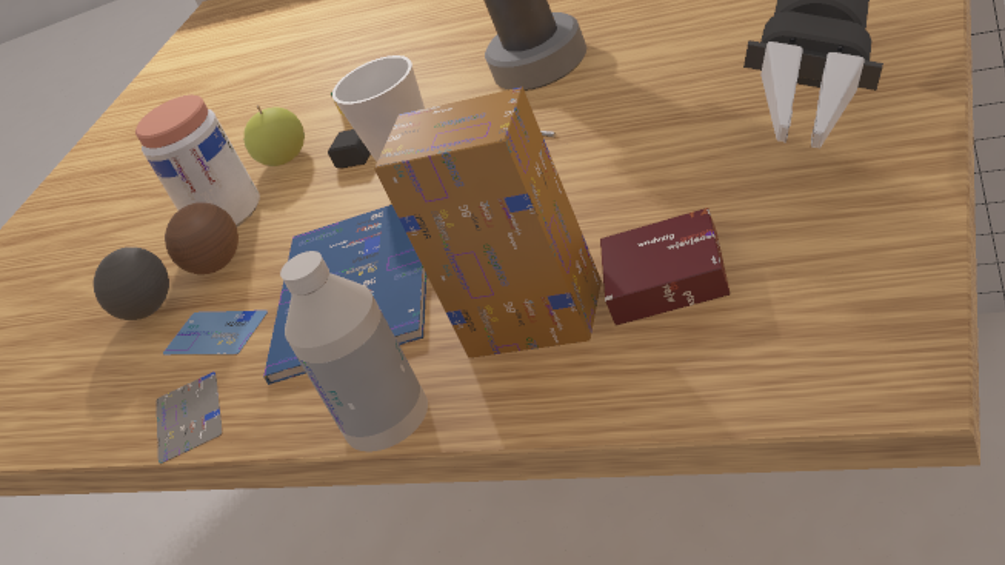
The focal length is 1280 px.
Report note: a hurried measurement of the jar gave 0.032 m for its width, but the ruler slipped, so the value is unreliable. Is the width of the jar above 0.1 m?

Nope.

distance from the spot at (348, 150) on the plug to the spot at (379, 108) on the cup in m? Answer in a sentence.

The distance from the spot at (348, 150) on the plug to the spot at (379, 108) on the cup is 0.107 m.

